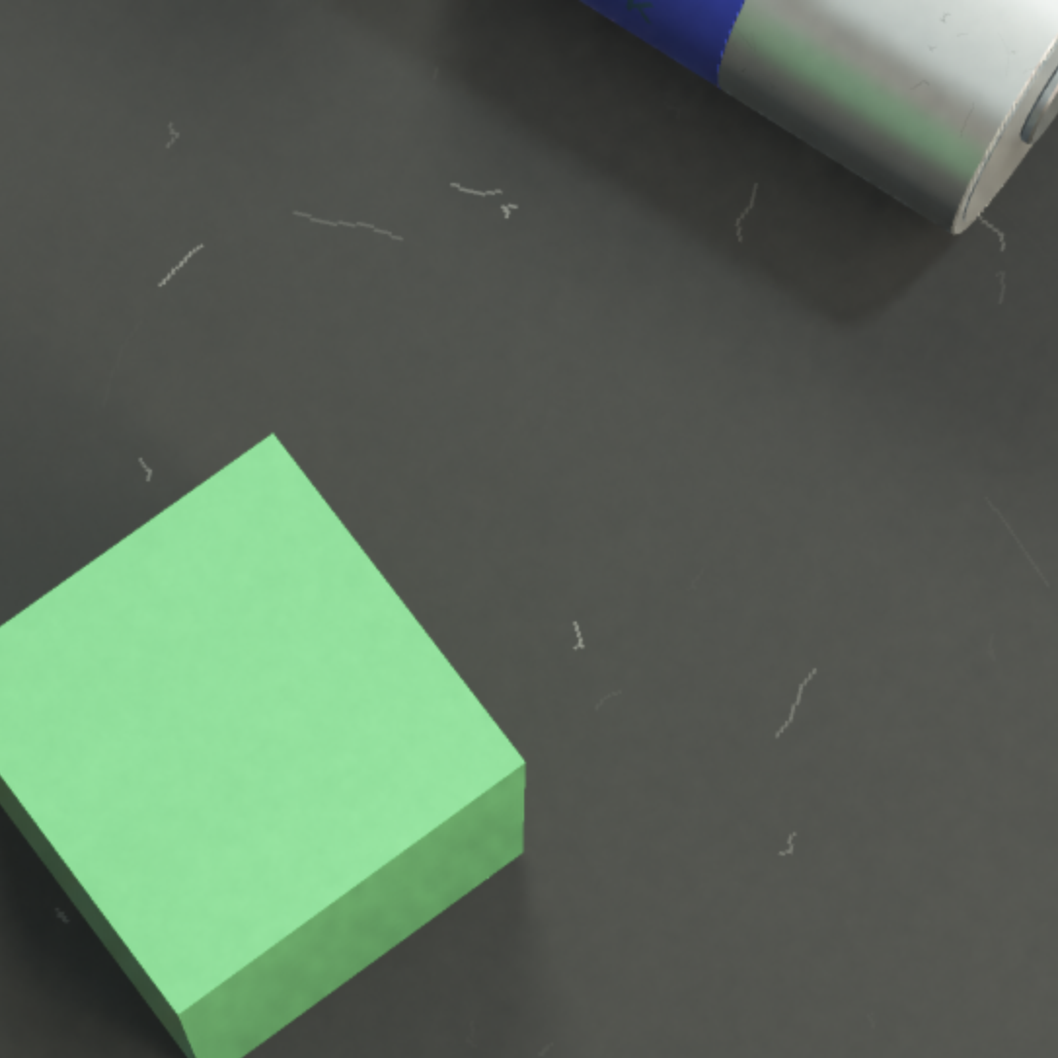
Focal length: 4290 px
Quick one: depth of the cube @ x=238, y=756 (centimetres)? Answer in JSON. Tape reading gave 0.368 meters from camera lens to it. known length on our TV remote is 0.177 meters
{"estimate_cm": 36.8}
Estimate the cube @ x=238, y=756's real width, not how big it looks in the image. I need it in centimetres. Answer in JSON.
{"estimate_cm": 3.8}
